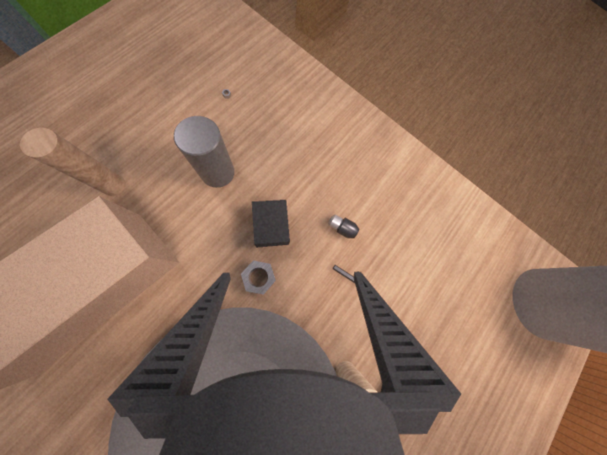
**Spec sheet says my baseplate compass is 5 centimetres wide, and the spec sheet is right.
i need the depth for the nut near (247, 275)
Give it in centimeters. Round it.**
25

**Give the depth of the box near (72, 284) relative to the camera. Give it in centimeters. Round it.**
19

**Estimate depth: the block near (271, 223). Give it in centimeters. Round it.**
25

